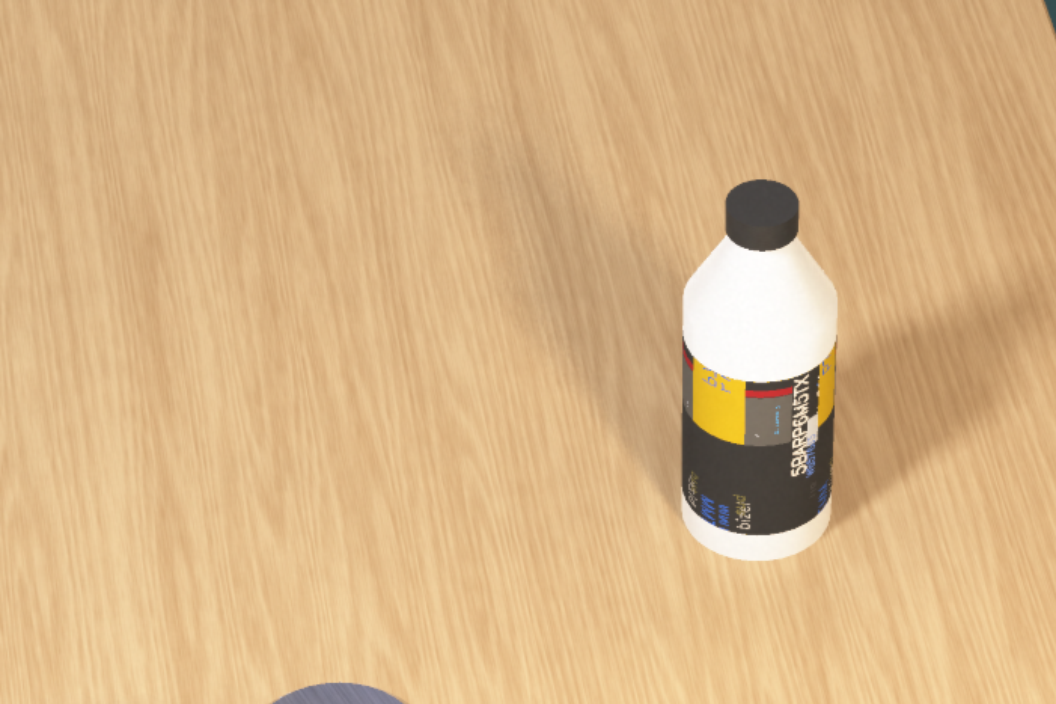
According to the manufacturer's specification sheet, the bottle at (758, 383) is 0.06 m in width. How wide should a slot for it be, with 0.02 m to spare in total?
0.08 m
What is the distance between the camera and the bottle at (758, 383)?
2.11 m
